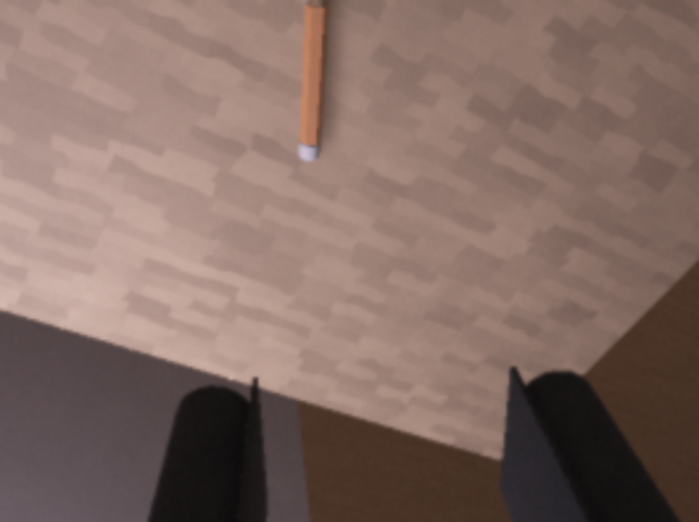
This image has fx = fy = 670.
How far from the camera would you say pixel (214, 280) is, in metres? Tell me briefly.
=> Maybe 0.397 metres.
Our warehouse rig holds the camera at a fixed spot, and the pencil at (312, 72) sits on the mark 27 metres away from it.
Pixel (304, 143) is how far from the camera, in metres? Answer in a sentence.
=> Pixel (304, 143) sits about 0.341 metres away.
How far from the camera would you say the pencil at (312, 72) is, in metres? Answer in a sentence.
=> That 27 metres doesn't fit this picture. I'd estimate 0.317 metres.
